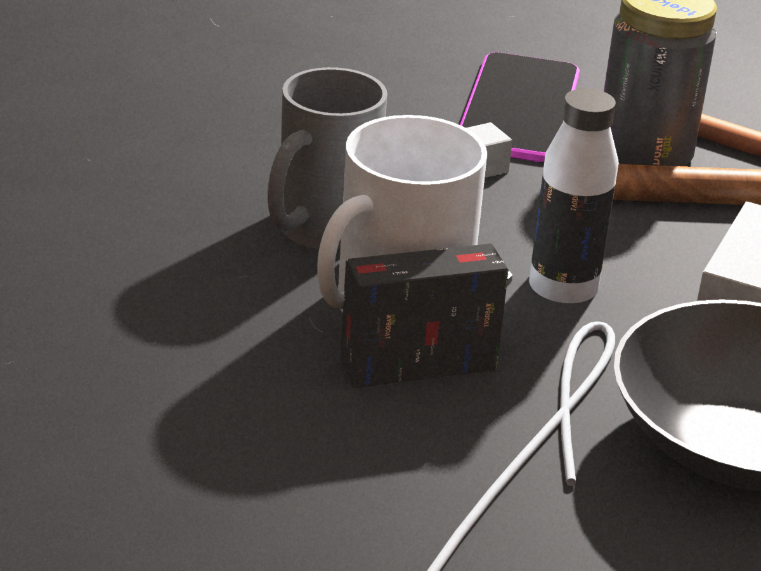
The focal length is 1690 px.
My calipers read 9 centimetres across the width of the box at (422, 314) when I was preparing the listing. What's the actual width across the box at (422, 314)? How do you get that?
Physical span ≈ 9.0 cm, as given
So the width is 9.0 cm.
